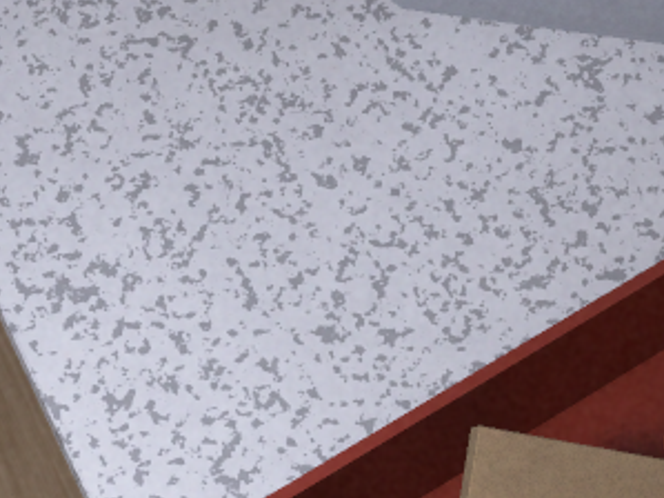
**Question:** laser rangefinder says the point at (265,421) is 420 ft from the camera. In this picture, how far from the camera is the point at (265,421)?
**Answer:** About 5 ft, going by the photo. Is 420 ft a typo?

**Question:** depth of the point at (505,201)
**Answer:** Approx. 5.2 ft.

